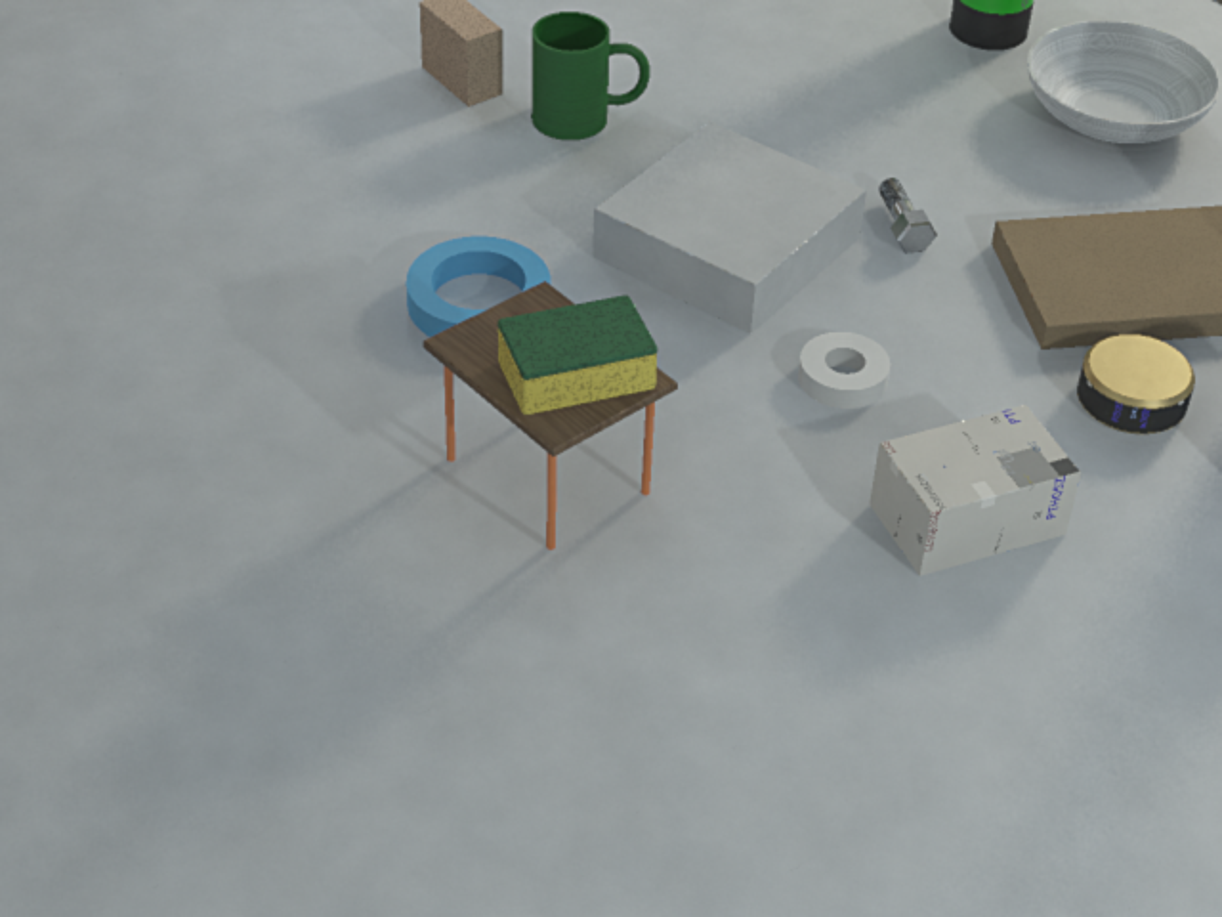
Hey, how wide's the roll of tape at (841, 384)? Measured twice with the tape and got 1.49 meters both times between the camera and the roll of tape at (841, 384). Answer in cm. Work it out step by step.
Depth: about 149.0 cm (from the question)
Endpoints: (799, 370), (888, 370)
Apparent size = 888 - 799 = 89 px
Focal length: about 2080 px
Physical size = depth * apparent size / focal length = 149.0 * 89 / 2080 = 6.4 cm
